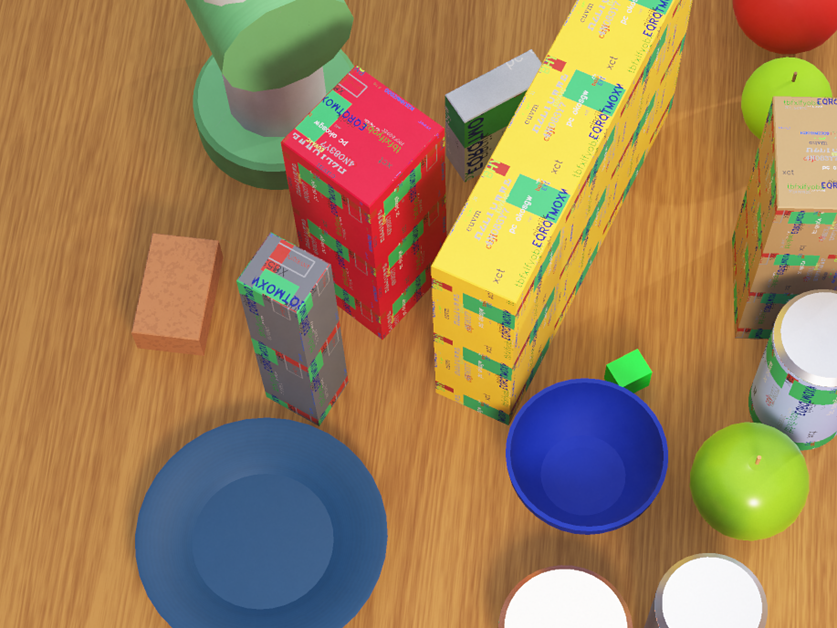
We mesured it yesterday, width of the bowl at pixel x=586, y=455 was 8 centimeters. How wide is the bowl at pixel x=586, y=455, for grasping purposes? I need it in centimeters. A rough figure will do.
8
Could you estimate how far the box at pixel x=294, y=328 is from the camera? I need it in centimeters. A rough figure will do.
87
